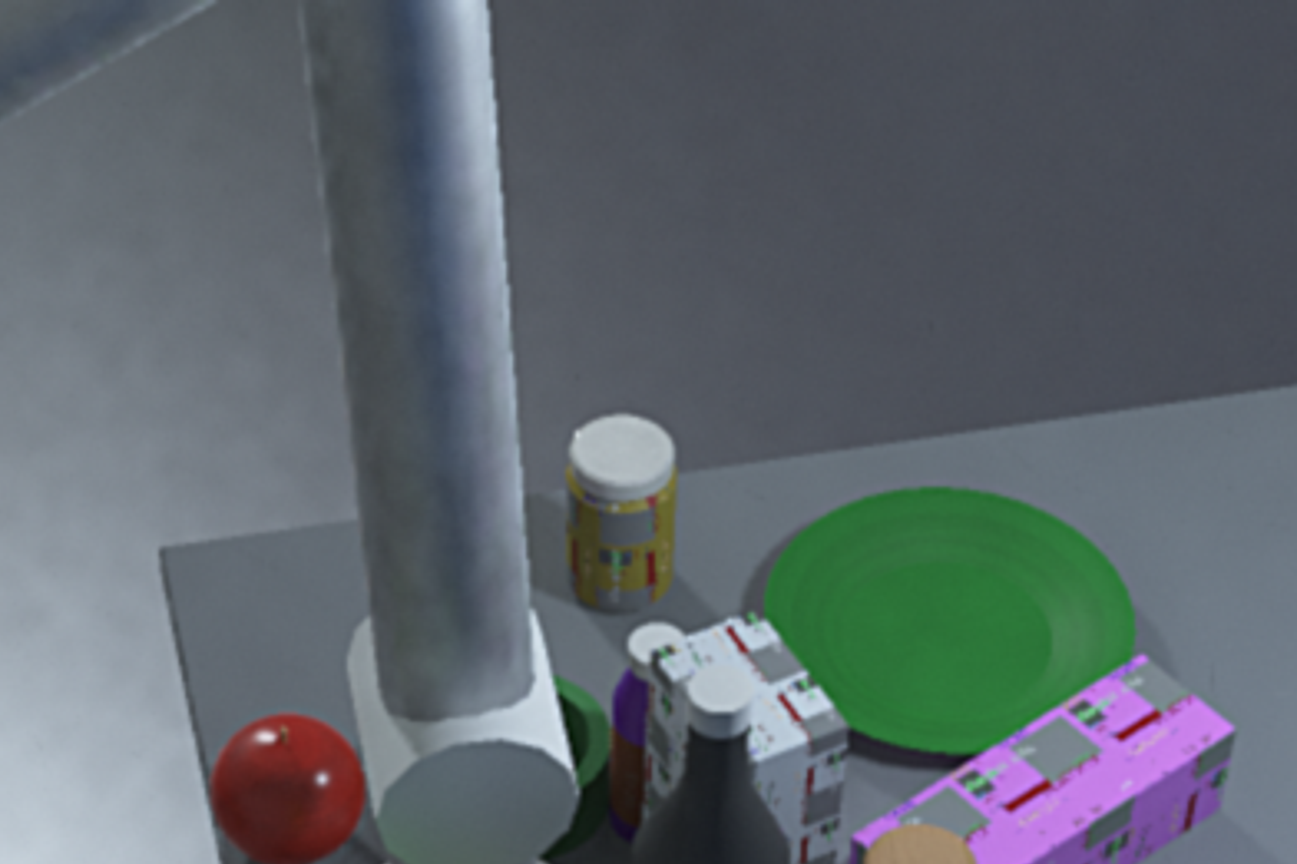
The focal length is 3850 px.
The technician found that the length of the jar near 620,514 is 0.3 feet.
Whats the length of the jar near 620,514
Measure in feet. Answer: 0.3 feet
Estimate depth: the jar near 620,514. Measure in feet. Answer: Approx. 5.8 feet
